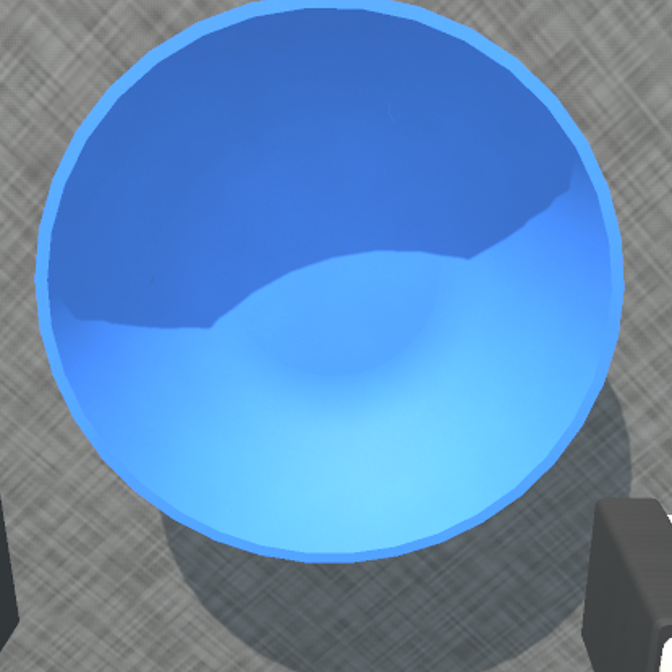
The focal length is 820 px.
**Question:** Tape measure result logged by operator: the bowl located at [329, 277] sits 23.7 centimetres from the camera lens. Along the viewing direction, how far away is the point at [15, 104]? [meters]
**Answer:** 0.227 m

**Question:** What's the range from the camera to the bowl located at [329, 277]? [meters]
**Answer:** 0.237 m

